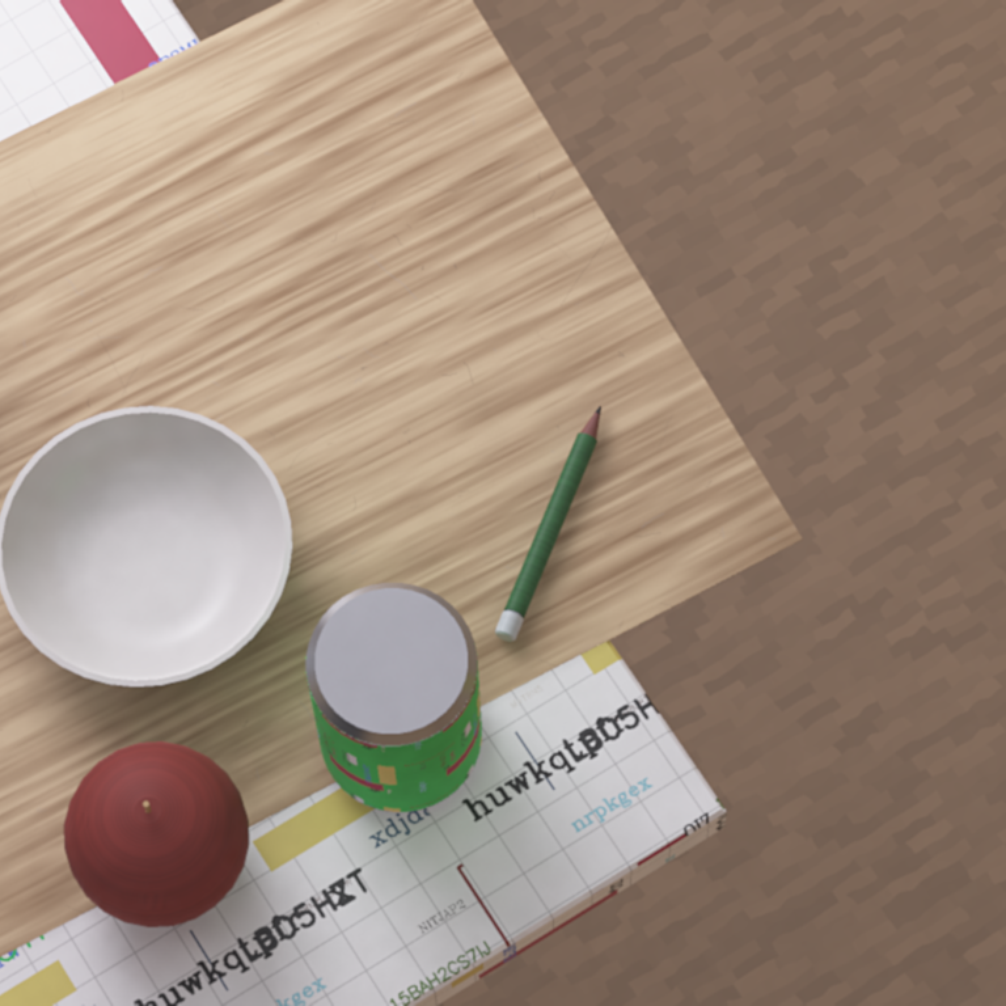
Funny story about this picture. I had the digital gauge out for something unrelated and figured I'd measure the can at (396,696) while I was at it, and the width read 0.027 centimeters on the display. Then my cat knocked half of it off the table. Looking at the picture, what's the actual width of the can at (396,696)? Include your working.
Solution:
0.027 centimeters can't be right, so I'll go by the picture.
Distance from the camera: about 168.4 cm
Edges: (312, 703), (478, 691)
Apparent size = sqrt((478 - 312)^2 + (703 - 691)^2) = 166 px
Focal length: about 3930 px
Actual size = distance from the camera * apparent size / focal length = 168.4 * 166 / 3930 = 7.1 cm
